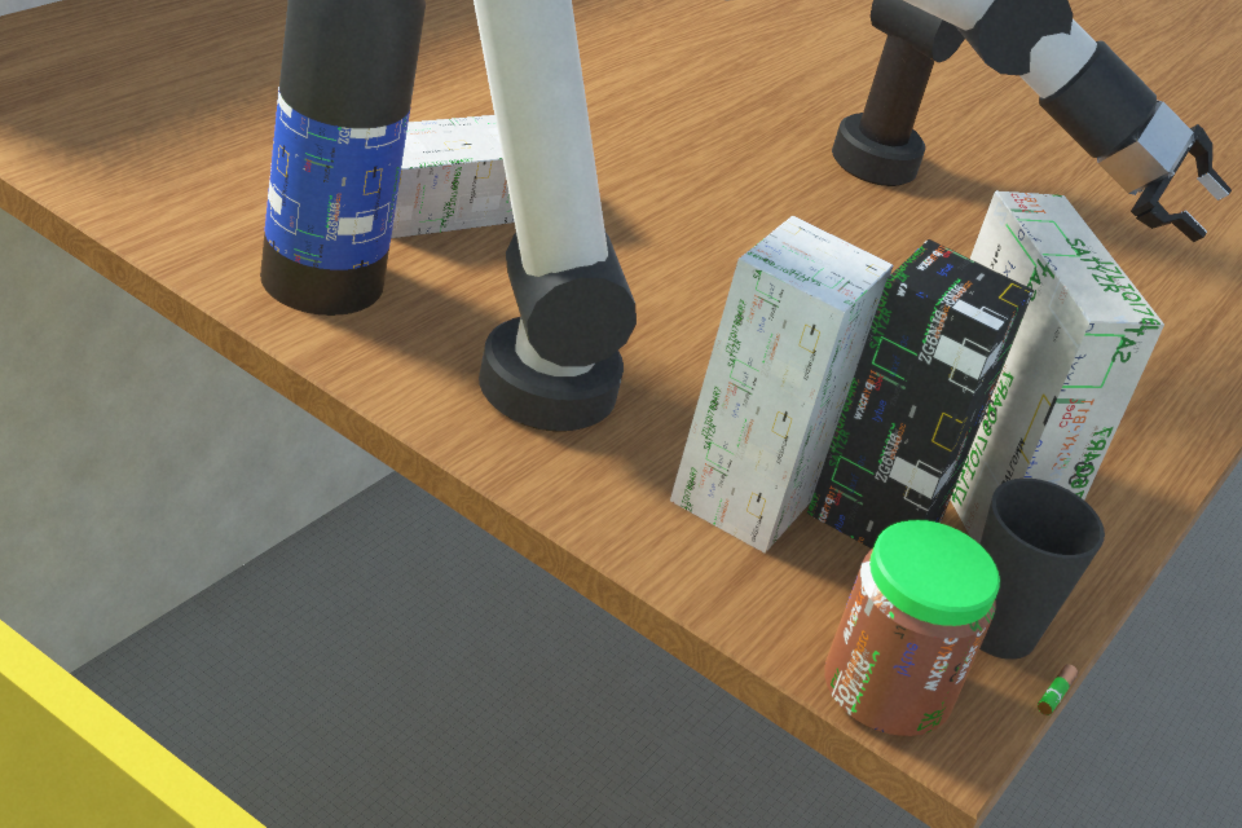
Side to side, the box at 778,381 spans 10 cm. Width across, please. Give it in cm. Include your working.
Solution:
Actual size = 10.0 cm (from the question)
Answer: 10.0 cm
